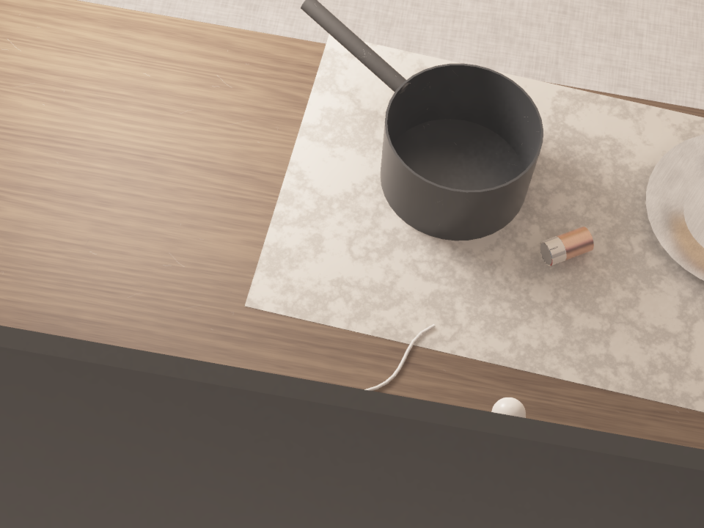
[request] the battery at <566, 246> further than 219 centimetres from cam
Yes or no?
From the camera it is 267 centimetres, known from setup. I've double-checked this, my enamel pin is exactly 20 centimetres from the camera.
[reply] Yes.
